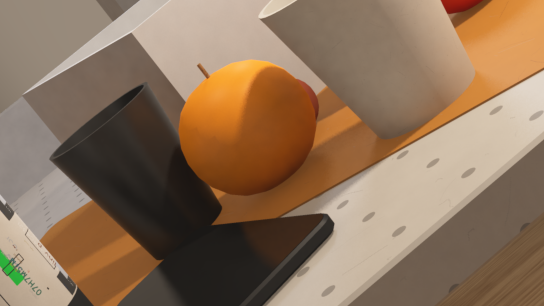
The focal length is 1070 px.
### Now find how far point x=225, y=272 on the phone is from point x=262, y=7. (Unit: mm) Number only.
282

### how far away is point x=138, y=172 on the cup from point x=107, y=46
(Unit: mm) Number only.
156

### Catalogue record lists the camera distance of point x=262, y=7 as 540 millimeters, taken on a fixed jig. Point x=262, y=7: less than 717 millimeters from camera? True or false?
true

